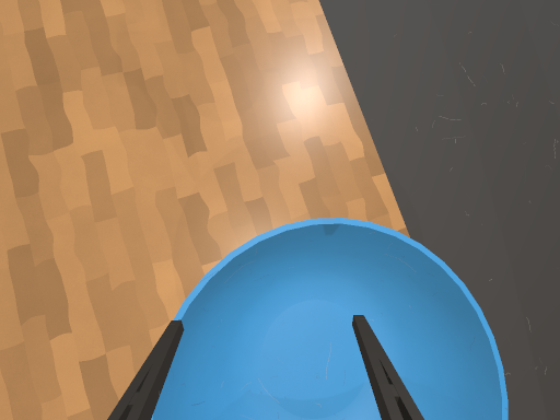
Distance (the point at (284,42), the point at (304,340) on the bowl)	21.3 centimeters
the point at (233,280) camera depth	13.1 centimeters
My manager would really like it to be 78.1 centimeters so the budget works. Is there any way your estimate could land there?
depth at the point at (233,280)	13.1 centimeters
